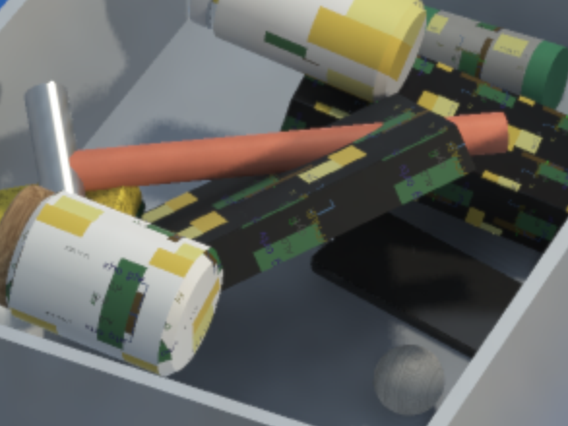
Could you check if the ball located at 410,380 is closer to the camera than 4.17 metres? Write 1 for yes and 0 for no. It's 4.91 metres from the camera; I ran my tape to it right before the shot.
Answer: 0
